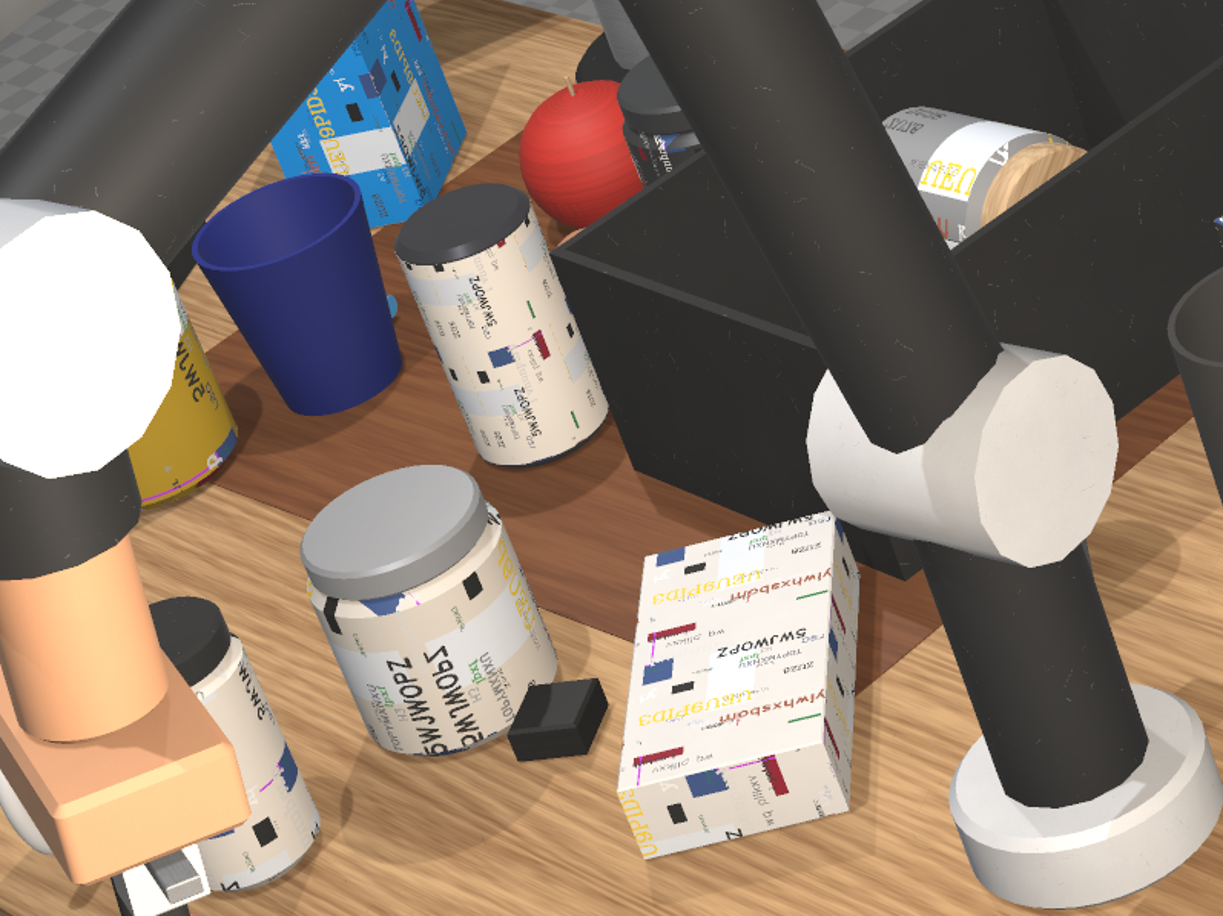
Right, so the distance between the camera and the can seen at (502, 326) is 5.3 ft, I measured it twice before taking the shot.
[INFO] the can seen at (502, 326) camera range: 5.3 ft
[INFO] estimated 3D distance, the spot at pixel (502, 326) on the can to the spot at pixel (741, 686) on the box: 0.8 ft
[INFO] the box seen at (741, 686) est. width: 0.2 ft
